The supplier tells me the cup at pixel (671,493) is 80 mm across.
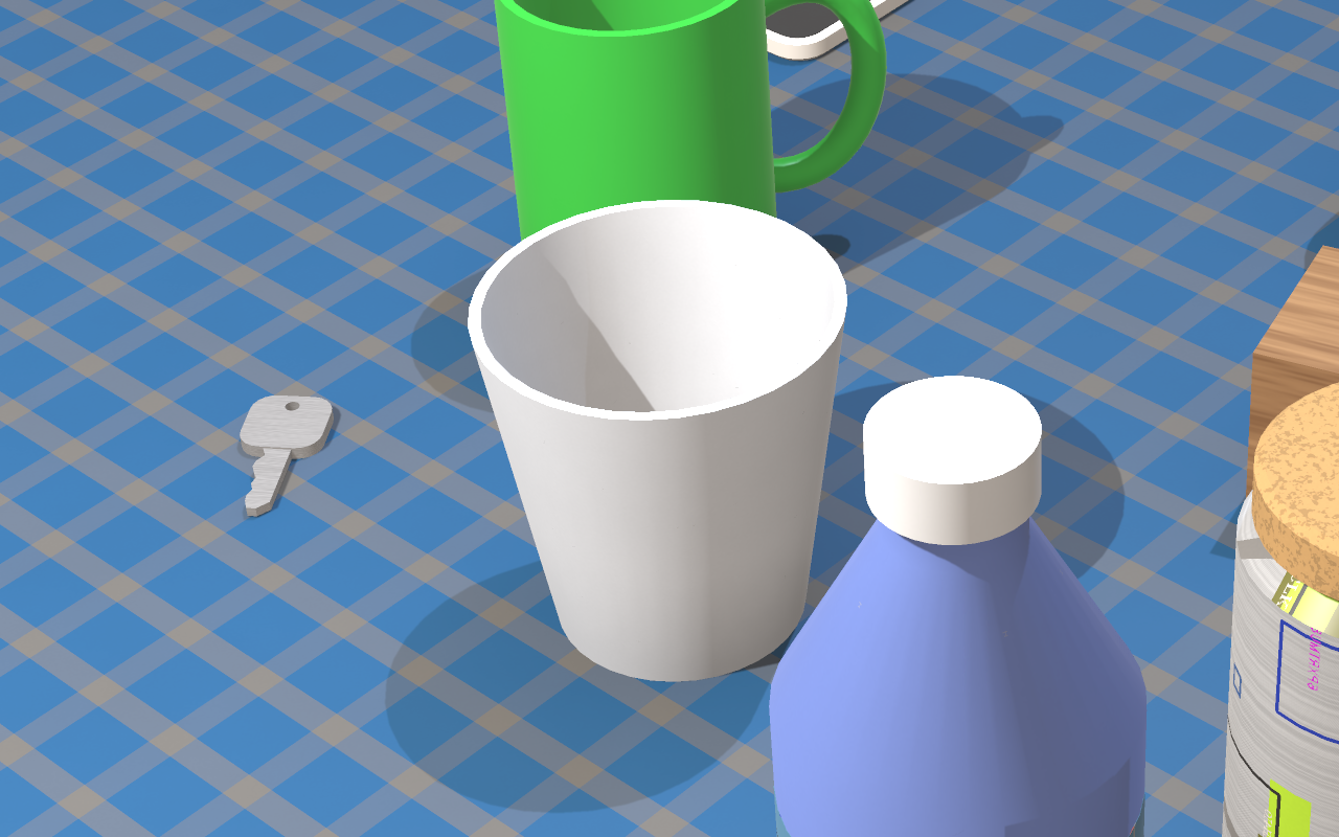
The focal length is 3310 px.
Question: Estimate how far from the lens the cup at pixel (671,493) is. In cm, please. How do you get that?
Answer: Physical size = 8.0 cm (as stated)
Endpoints: (495, 415), (824, 461)
Size in the image = sqrt((824 - 495)^2 + (461 - 415)^2) = 332 px
Depth = focal length * physical size / size in the image = 3310 * 8.0 / 332 = 79.8 cm
